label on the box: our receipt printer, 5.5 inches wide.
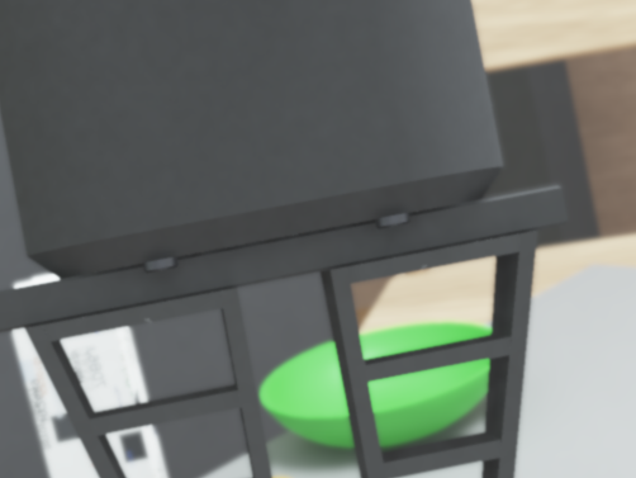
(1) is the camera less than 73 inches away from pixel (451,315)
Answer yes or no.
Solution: No.
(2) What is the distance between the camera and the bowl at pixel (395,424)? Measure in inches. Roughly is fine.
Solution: About 51 inches.
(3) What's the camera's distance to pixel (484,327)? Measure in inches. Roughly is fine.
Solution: About 55 inches.
